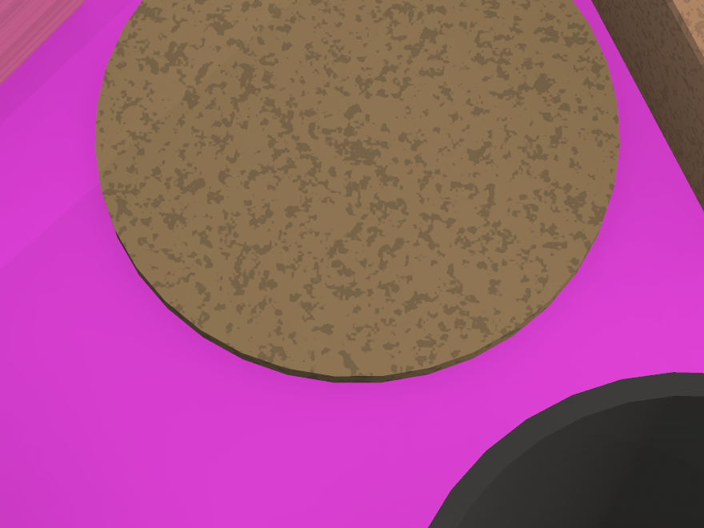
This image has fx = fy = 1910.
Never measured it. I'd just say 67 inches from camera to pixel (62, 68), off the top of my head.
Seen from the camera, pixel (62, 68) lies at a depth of 14 inches.
